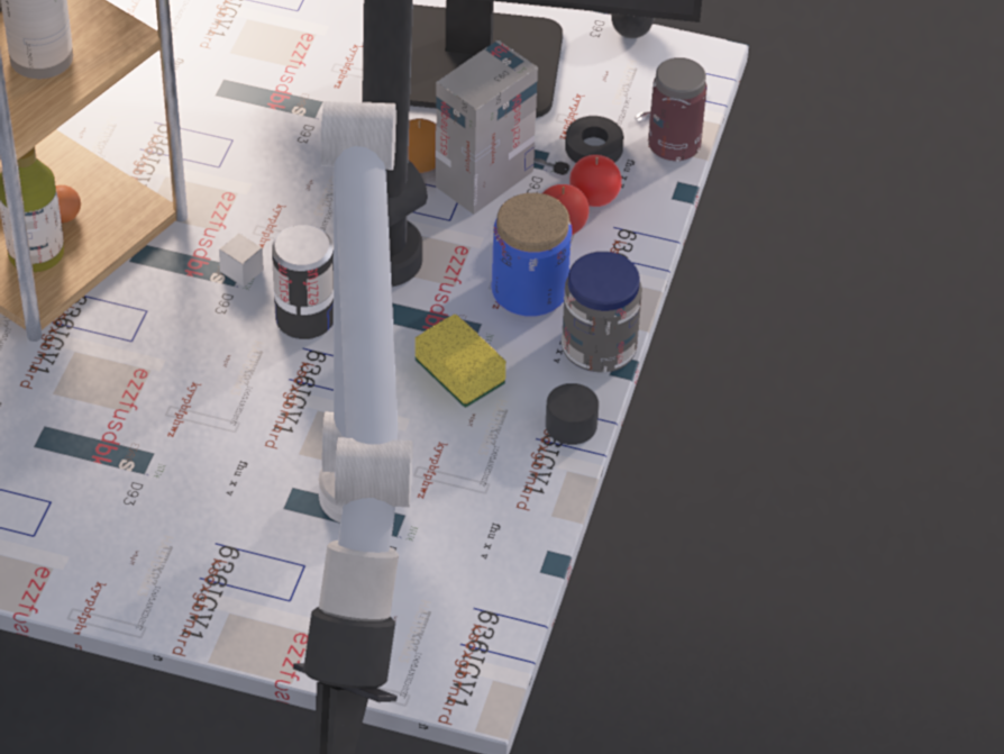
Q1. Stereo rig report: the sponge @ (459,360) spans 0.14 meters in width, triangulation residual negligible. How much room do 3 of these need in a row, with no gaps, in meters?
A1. 0.42 meters

